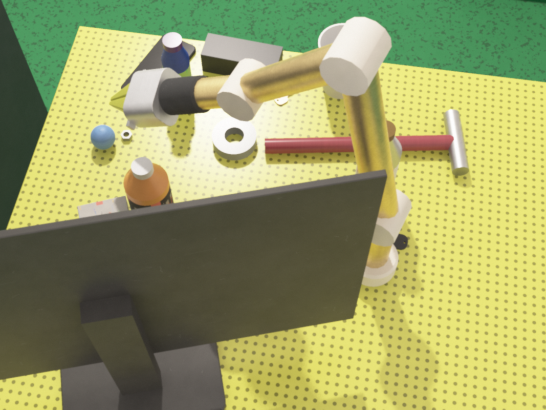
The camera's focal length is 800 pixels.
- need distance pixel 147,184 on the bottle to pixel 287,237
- 36.6 cm
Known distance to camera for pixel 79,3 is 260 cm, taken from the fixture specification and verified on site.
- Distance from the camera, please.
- 260 cm
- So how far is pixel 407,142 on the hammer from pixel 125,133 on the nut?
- 47.2 cm
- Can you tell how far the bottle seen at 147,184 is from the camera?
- 116.8 cm
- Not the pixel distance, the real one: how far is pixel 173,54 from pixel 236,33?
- 129.5 cm
